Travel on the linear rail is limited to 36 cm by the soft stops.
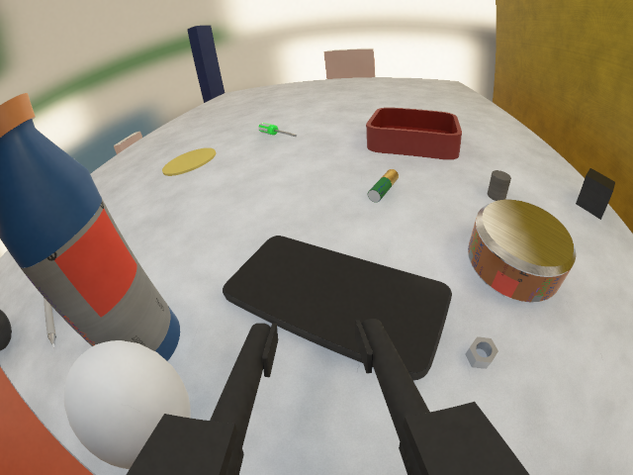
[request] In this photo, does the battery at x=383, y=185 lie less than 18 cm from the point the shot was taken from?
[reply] No.
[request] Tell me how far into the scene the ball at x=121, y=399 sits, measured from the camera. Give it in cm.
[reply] 8 cm.
